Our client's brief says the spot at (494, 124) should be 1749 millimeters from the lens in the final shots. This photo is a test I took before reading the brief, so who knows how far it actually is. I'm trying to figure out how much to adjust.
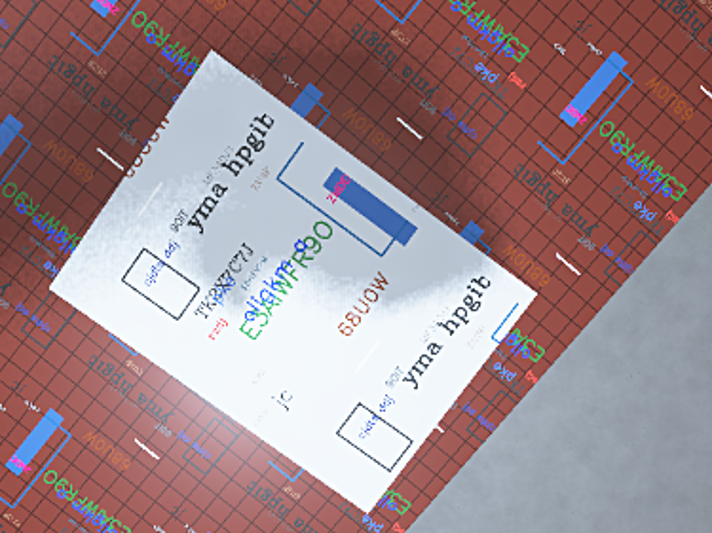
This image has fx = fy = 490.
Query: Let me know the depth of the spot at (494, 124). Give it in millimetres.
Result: 390 millimeters
